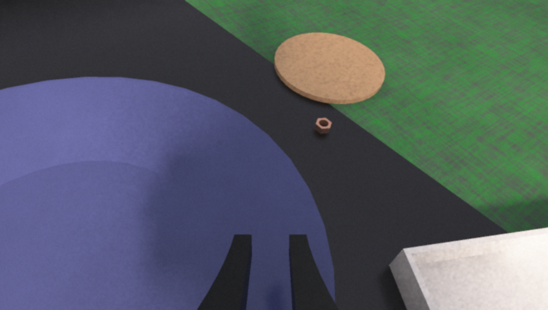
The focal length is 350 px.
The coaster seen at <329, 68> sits 27.2 cm from the camera.
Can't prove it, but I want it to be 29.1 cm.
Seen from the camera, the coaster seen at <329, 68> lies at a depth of 27.2 cm.
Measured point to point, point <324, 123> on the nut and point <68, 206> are 15.7 cm apart.
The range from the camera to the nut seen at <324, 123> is 23.5 cm.
